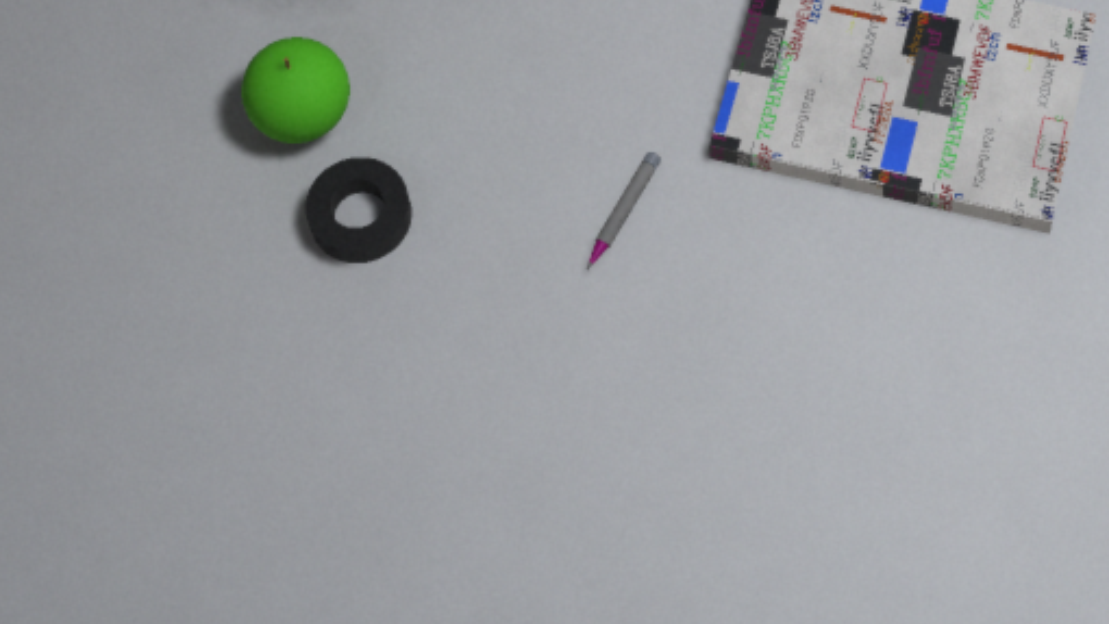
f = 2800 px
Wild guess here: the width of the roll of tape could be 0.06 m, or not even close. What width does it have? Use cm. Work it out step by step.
Depth ≈ 168.7 cm
Edge pixels: (309, 226), (408, 193)
Apparent span = √((408 − 309)² + (226 − 193)²) = 104 px
Real span = depth × apparent span ÷ focal length = 168.7 × 104 ÷ 2800 = 6.3 cm
